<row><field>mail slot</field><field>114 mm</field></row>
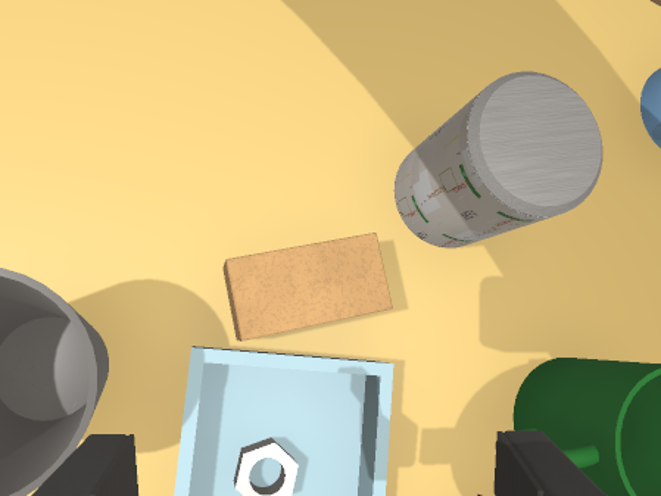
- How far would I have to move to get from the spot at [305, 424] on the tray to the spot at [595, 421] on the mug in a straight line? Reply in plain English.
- Approximately 160 mm.
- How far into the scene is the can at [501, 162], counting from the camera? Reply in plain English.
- Approximately 260 mm.
